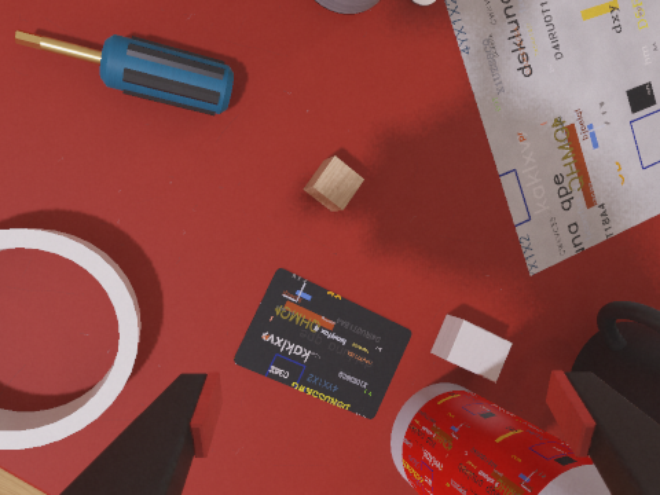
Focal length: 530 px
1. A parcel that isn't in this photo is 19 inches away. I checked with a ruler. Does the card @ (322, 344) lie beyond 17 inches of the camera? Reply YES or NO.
NO
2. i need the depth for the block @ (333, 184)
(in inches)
10
